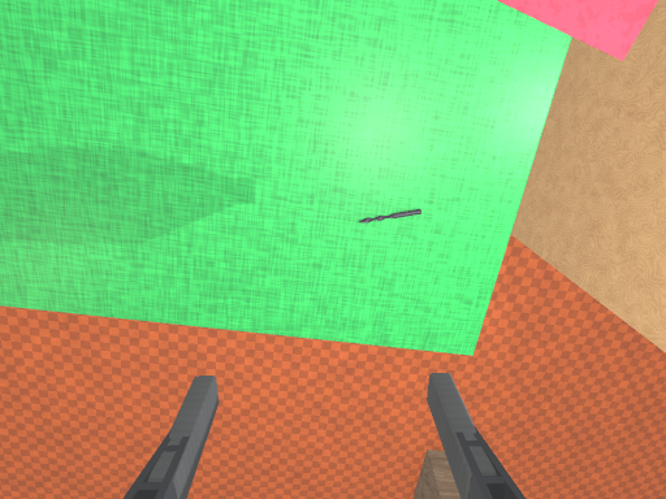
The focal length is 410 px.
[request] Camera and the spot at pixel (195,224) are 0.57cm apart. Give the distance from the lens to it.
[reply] It looks closer to 42.4cm, so I'd double-check that 0.57cm.
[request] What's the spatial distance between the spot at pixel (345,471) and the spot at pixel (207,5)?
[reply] 143.7cm
